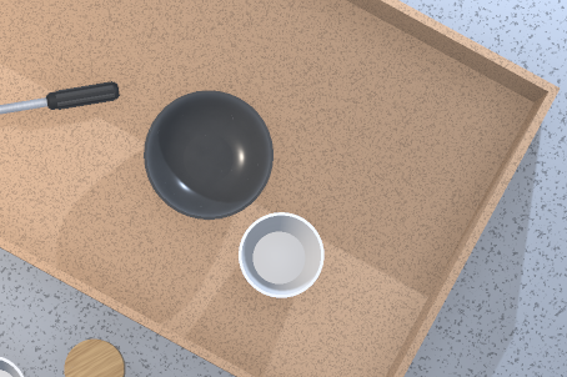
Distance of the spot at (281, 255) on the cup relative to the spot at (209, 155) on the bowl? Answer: 0.13 meters
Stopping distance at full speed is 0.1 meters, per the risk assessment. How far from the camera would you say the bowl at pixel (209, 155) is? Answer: 2.93 meters
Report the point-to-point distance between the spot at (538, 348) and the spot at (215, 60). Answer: 0.44 meters
